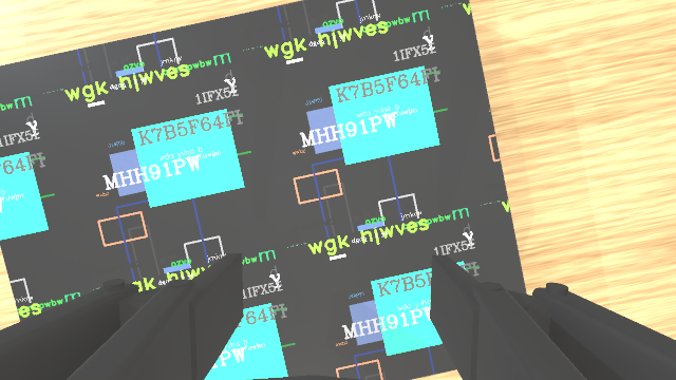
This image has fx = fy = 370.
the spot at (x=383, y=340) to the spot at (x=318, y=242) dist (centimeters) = 4.7
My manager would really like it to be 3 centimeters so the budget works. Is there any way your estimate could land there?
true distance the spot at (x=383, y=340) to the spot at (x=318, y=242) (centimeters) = 4.7
